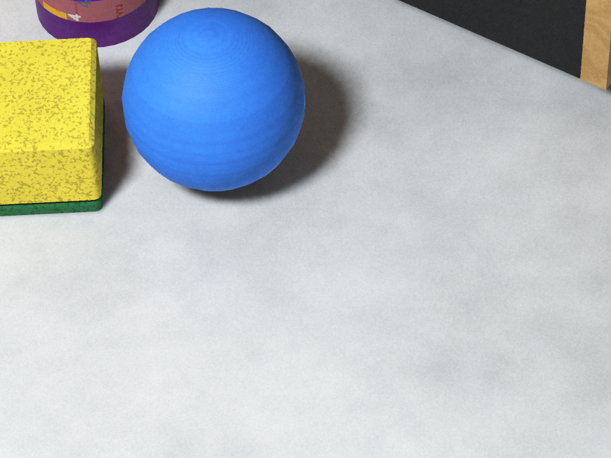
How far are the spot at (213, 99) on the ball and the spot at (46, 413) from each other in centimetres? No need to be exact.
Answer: 13 centimeters
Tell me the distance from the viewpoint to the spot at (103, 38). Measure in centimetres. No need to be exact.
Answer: 104 centimeters
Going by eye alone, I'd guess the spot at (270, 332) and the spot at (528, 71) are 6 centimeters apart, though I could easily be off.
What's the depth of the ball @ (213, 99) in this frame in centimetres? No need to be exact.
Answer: 93 centimeters
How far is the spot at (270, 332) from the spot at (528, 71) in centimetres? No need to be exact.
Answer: 17 centimeters
